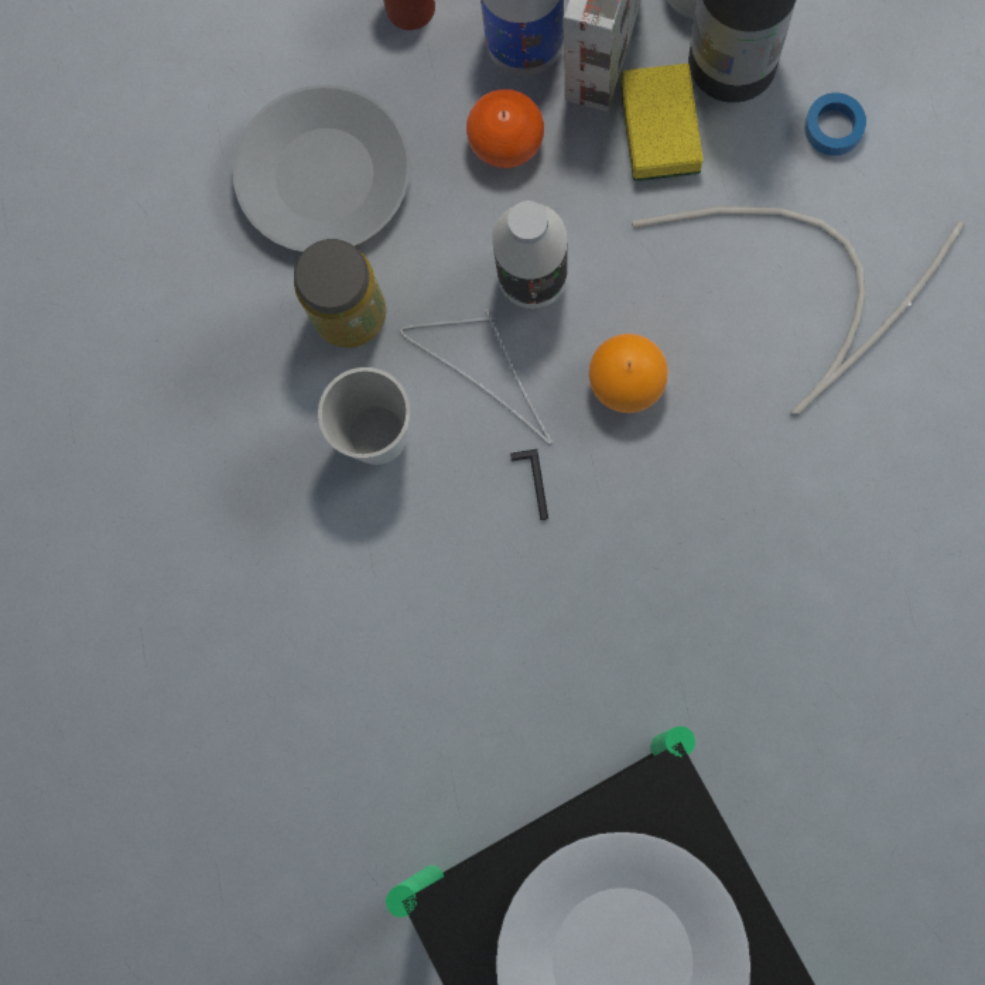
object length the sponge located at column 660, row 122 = 0.09 meters.
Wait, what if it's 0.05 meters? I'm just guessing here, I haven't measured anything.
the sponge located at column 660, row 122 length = 0.09 meters.
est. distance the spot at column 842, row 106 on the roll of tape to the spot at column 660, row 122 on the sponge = 0.16 meters.
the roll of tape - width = 0.05 meters.
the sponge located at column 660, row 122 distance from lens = 1.47 meters.
